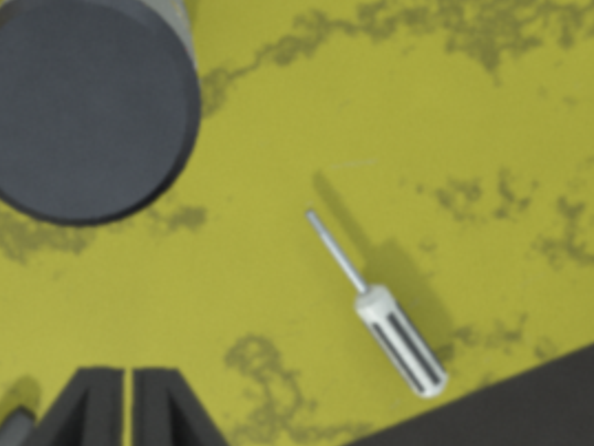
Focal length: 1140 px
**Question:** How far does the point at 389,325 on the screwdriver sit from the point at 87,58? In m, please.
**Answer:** 0.194

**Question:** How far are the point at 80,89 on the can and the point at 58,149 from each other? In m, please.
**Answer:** 0.017

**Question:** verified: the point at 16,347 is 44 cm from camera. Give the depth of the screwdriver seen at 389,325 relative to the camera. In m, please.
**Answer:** 0.439

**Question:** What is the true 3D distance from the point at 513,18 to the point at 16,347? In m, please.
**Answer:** 0.223

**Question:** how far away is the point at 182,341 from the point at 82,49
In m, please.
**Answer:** 0.185

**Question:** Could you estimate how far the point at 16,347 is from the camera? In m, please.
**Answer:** 0.44

